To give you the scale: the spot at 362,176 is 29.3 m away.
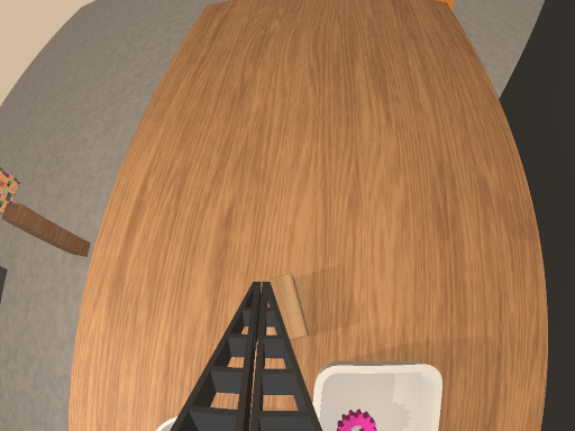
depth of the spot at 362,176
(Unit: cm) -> I think there's been a mix-up: it looks like 29.3 cm, not 29.3 m.
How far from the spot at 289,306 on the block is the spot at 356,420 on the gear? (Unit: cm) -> 10.8 cm.
